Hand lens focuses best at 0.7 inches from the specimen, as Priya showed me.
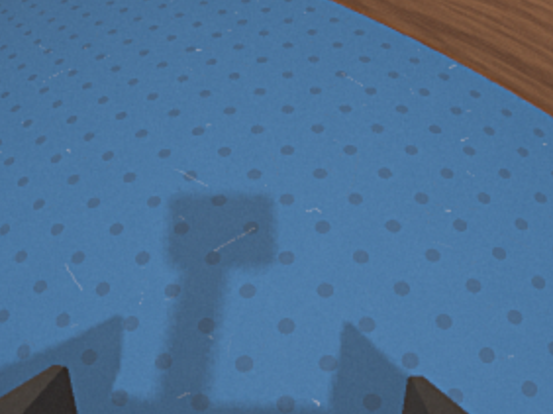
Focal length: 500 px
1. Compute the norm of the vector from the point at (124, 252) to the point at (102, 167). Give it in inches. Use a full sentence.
The vector from the point at (124, 252) to the point at (102, 167) has a length of 2.2 inches.
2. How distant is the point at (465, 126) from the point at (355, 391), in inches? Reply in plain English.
Straight-line distance, the point at (355, 391) to the point at (465, 126): 6 inches.
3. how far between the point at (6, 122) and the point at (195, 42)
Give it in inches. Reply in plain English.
Straight-line distance, the point at (6, 122) to the point at (195, 42): 5 inches.
